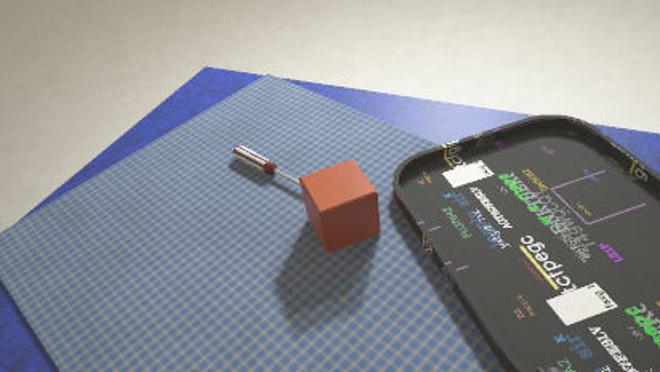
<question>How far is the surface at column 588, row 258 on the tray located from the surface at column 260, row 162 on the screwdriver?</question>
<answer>About 12 in apart.</answer>
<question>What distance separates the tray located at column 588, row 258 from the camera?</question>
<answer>I'd say 14.8 in.</answer>
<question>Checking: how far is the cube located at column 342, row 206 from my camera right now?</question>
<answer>Depth: 15.3 in.</answer>
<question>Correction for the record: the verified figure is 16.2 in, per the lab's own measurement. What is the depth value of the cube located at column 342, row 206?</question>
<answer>It's 16.2 in away.</answer>
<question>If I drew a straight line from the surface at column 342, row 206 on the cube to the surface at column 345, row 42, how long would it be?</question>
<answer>It comes to 73.5 in.</answer>
